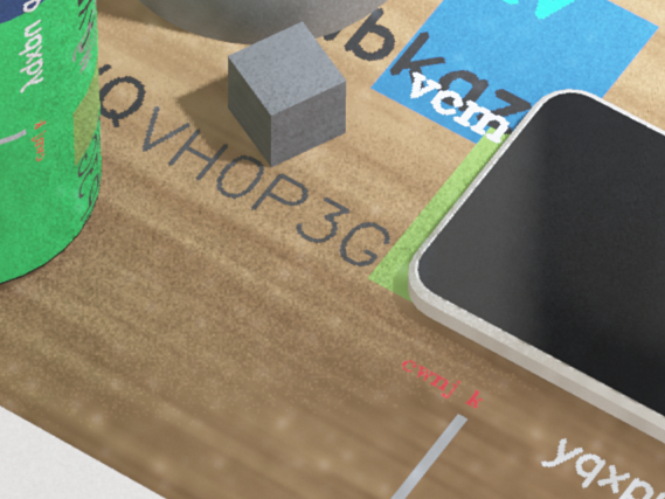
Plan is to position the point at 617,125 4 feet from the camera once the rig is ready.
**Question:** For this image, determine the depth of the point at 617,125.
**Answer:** 5 feet

